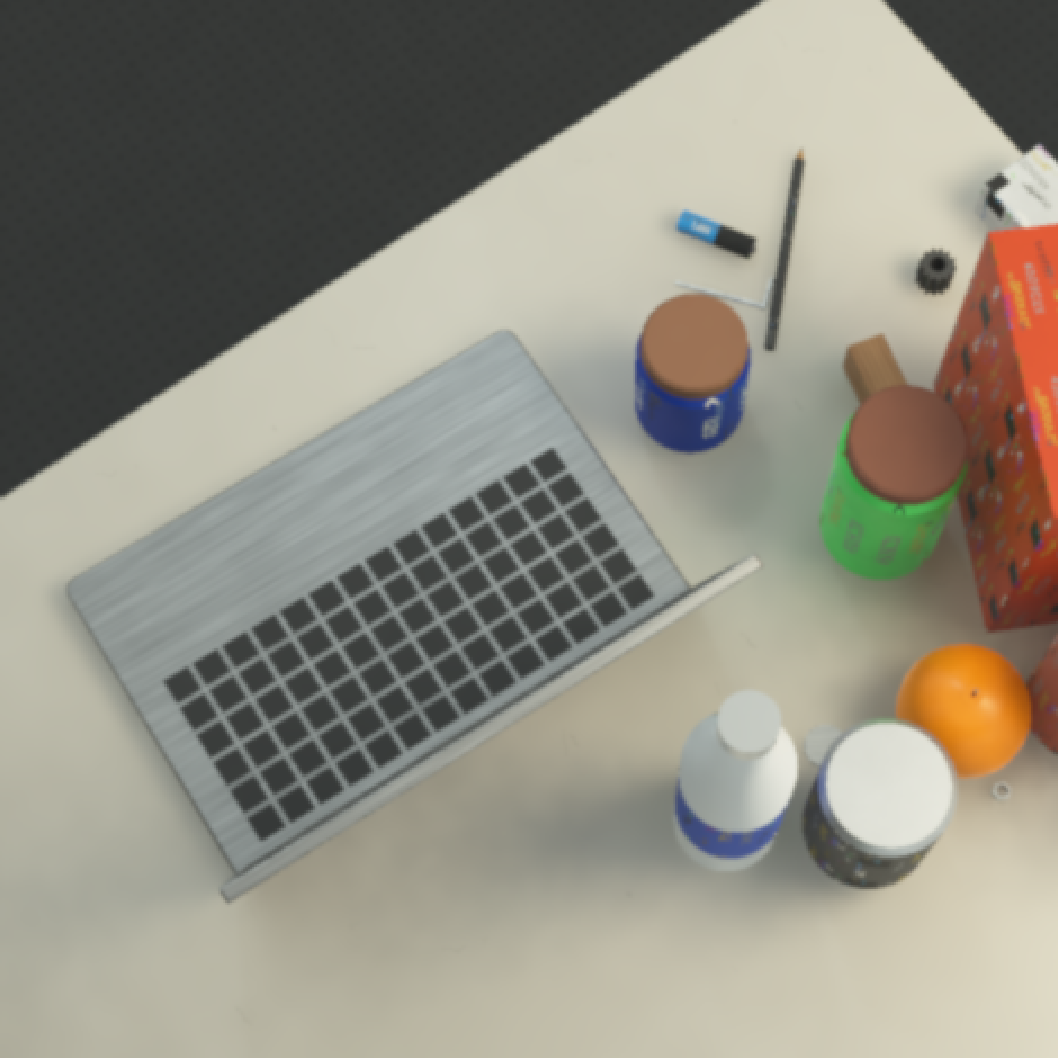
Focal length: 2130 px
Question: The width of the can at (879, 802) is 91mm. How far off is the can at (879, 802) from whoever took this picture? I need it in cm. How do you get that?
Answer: Real size = 9.1 cm (given)
Opposite edges: (818, 773), (939, 834)
Size in the image = sqrt((939 - 818)^2 + (834 - 773)^2) = 136 px
Depth = focal length * real size / size in the image = 2130 * 9.1 / 136 = 142.5 cm
